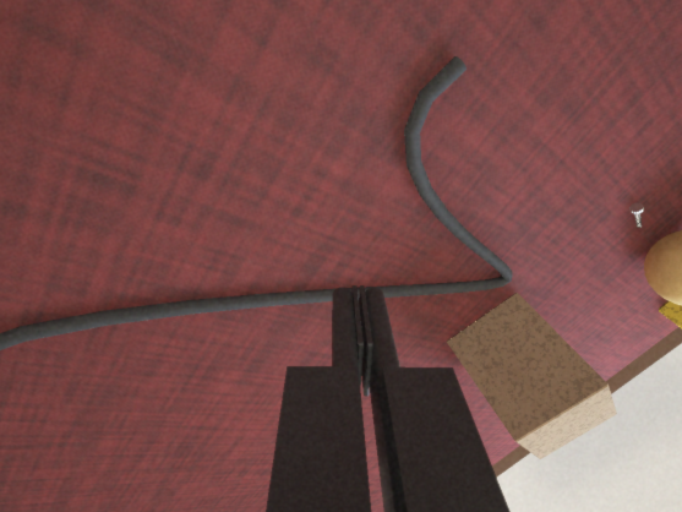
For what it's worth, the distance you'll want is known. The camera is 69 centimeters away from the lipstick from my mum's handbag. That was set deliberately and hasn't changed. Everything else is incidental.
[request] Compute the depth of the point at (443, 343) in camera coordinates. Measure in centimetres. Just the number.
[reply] 28.1
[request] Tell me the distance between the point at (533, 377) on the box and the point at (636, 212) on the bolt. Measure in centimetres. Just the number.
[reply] 12.6
